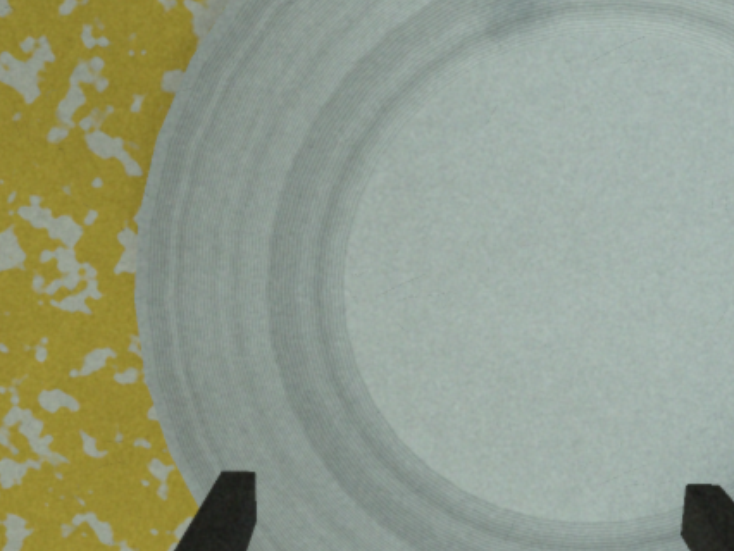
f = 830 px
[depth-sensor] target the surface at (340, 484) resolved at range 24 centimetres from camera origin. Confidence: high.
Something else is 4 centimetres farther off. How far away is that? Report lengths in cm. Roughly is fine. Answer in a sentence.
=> It works out to 28 centimetres.
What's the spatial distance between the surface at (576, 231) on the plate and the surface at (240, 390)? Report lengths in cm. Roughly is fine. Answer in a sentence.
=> It comes to 10 centimetres.
